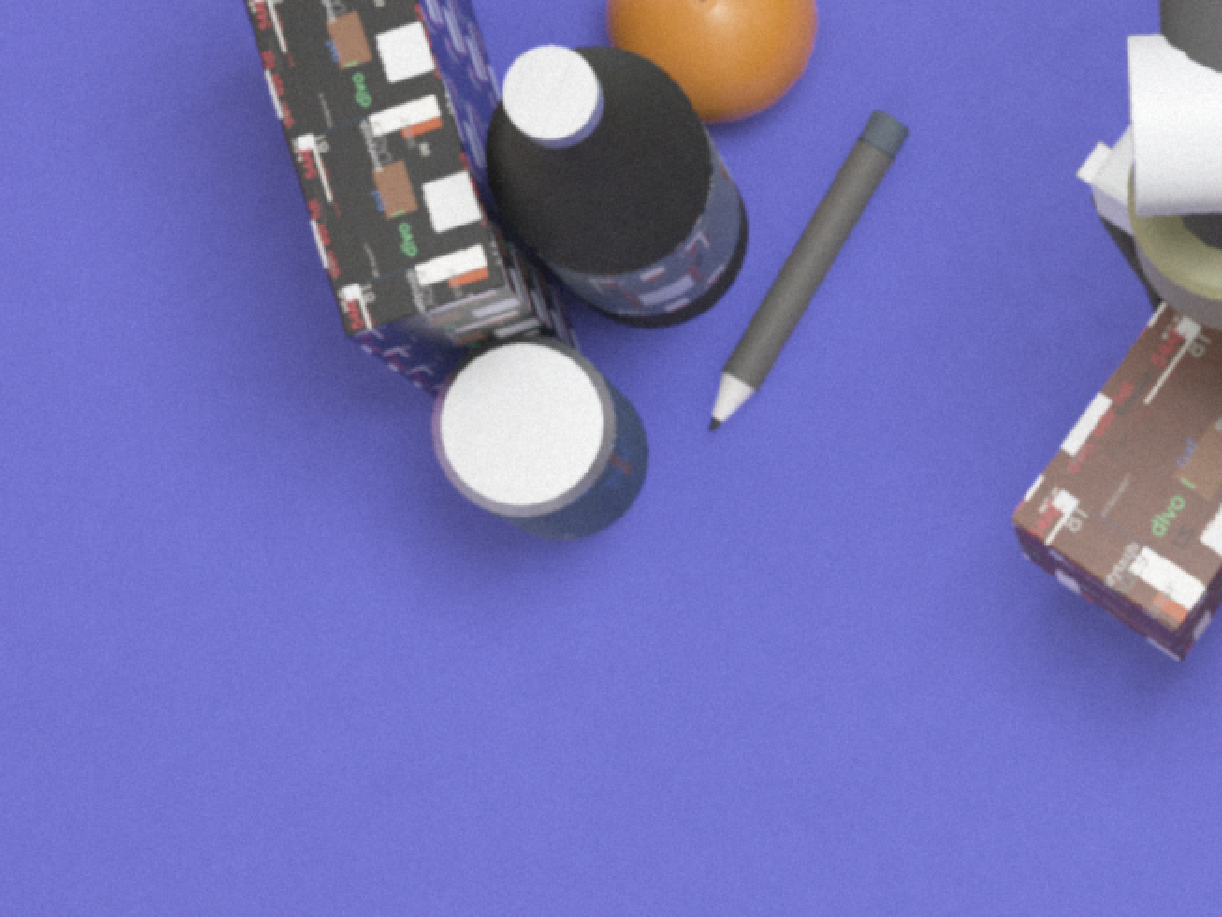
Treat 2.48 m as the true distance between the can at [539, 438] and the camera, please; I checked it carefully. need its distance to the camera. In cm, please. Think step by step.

Depth = 248.0 cm (your figure)
There's nothing to calculate: the depth is 248.0 cm.
